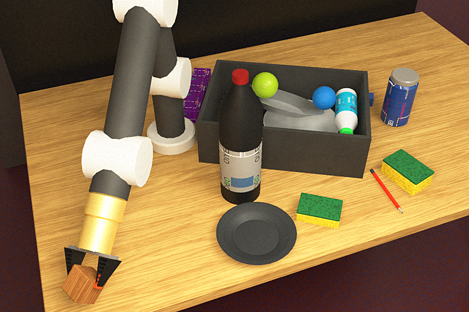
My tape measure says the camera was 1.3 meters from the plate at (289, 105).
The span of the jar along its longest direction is 0.15 meters.
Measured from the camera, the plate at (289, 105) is 1.3 meters away.
